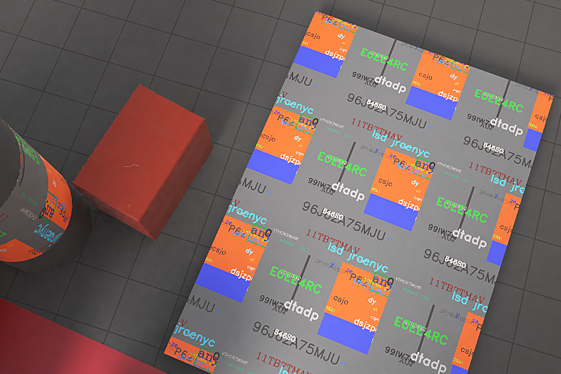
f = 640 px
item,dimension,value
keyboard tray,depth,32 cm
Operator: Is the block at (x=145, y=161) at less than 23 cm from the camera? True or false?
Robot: False.
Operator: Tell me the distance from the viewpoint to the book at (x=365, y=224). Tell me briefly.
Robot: The z-distance from the camera to the book at (x=365, y=224) is 39 cm.
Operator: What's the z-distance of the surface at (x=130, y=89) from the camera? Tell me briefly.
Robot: Along the camera's viewing axis, the surface at (x=130, y=89) is 43 cm out.
